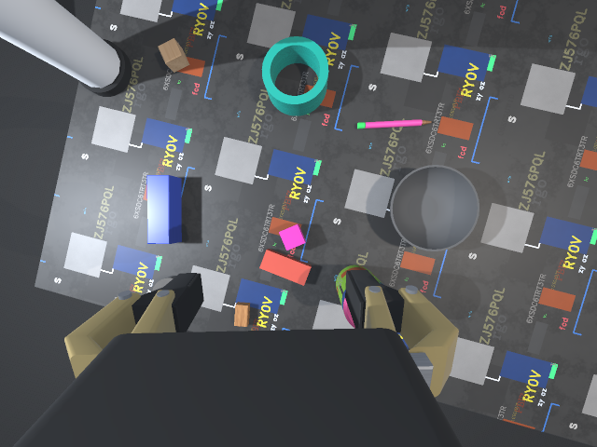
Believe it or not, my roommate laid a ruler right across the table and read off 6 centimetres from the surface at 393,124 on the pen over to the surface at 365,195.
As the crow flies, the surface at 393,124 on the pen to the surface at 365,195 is 6 centimetres.
